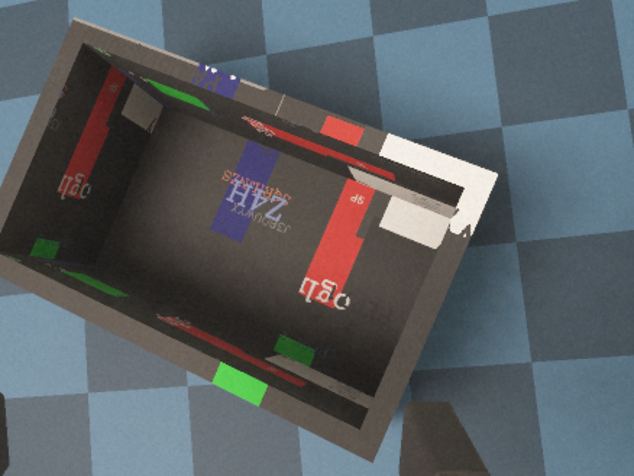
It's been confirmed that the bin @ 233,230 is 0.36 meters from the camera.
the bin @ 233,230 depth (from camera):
0.36 meters
